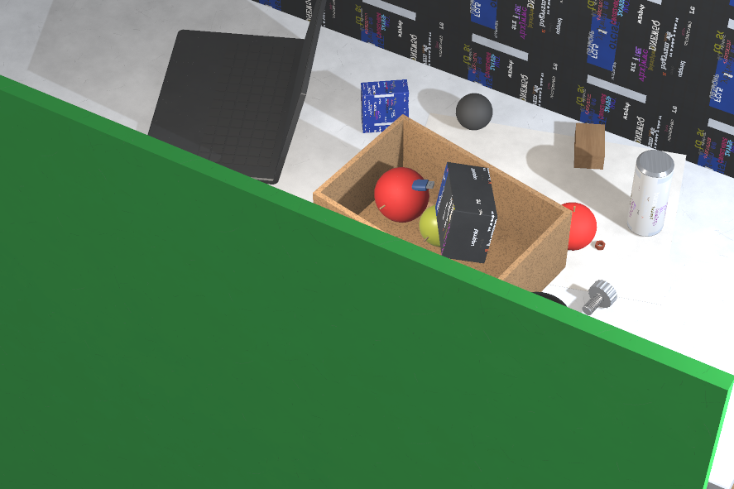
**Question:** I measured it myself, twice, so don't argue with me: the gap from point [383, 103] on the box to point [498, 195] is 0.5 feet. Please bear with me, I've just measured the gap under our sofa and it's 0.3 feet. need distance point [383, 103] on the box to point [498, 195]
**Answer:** 0.5 feet.

